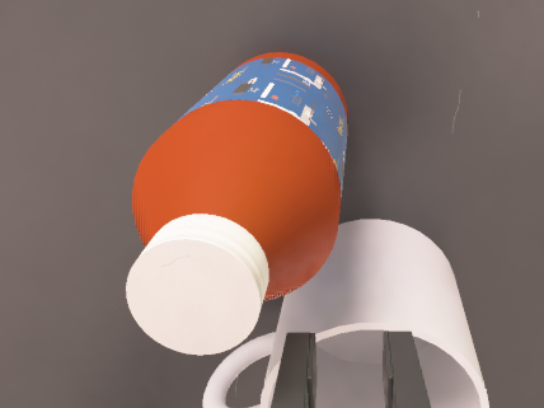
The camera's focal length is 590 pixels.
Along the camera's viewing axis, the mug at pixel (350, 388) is 295 millimetres out.
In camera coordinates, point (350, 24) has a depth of 249 millimetres.
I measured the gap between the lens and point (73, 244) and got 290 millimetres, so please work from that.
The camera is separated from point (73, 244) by 290 millimetres.
